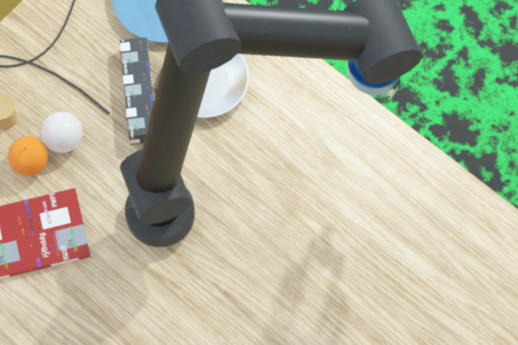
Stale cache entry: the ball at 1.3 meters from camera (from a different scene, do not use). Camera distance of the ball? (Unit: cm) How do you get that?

True size ≈ 6.6 cm
Endpoints: (42, 132), (81, 132)
Size in pixels = 81 - 42 = 39 px
Focal length ≈ 1630 px
Distance from the camera = focal length · true size / size in pixels = 1630 · 6.6 / 39 = 275.8 cm
